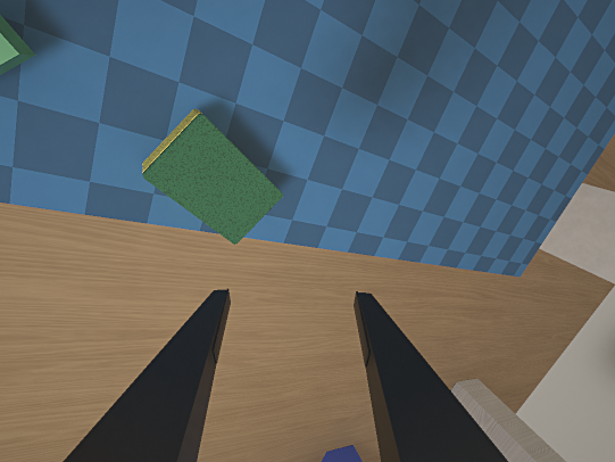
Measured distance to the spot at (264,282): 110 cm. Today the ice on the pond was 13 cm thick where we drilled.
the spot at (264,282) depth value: 110 cm
